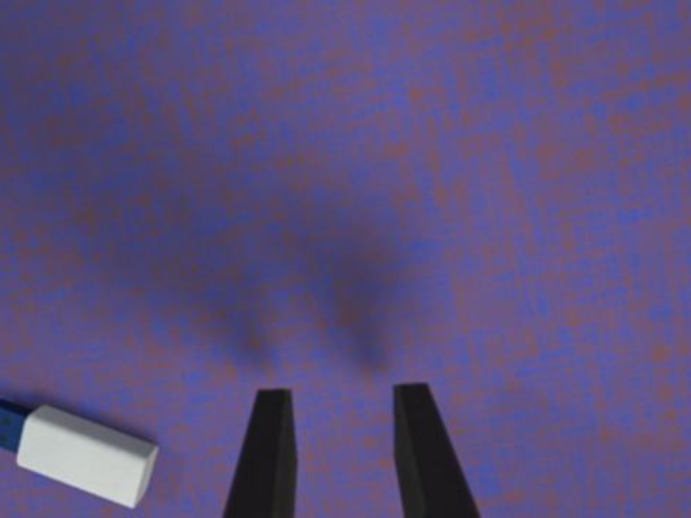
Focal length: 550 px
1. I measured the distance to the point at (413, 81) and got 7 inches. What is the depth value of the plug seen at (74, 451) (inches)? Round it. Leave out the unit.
8
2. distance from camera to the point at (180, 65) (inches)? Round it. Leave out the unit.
7
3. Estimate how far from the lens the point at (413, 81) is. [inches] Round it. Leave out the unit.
7
